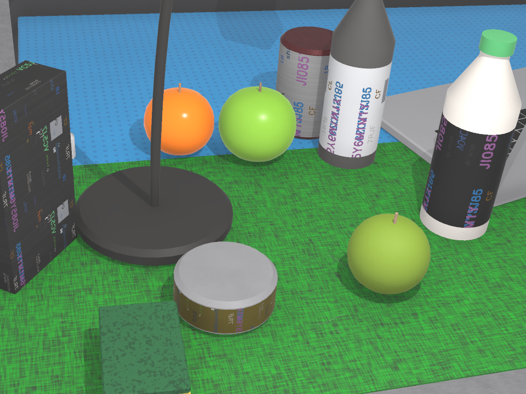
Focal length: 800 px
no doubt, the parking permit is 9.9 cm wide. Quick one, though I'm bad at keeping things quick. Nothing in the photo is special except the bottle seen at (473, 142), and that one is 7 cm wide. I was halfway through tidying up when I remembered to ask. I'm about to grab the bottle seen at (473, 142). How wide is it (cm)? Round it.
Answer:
The answer is 7 cm.
